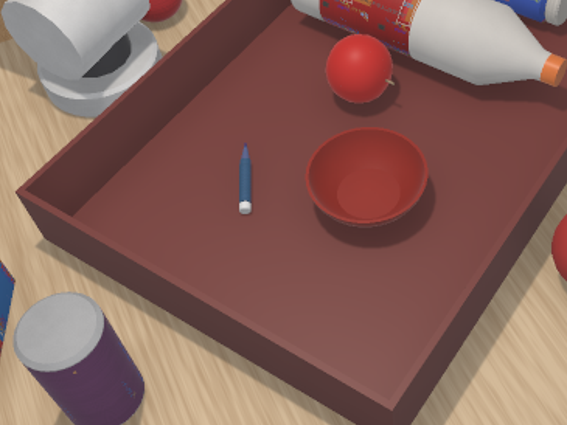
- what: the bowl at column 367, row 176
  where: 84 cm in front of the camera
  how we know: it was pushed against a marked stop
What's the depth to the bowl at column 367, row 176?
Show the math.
Depth = 84.0 cm, as given
There's nothing to calculate: the depth is 84.0 cm.
